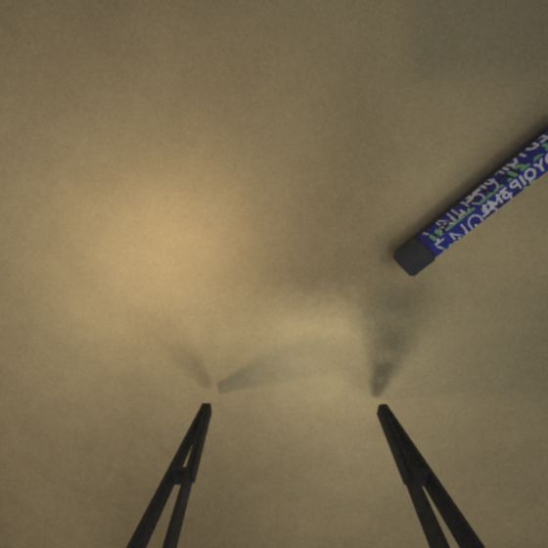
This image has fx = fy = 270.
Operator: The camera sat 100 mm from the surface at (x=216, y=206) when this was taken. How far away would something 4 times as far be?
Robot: 400 mm
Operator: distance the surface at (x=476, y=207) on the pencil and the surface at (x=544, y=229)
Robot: 35 mm
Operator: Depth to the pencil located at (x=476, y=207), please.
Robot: 87 mm
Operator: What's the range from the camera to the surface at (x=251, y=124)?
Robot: 89 mm
